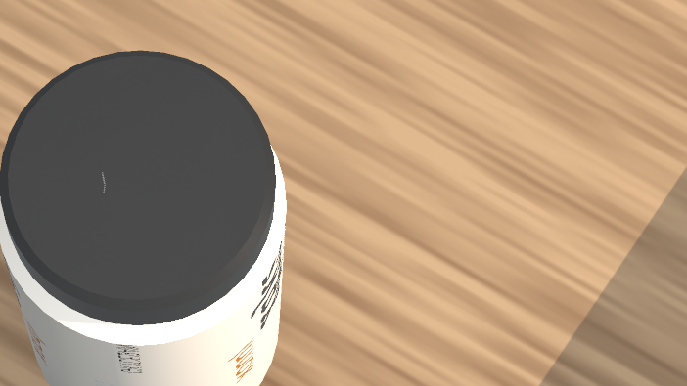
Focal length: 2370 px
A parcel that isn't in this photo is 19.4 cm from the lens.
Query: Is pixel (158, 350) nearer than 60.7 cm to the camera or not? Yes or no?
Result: Yes
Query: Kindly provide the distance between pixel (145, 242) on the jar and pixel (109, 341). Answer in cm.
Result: They're about 2.7 cm apart.
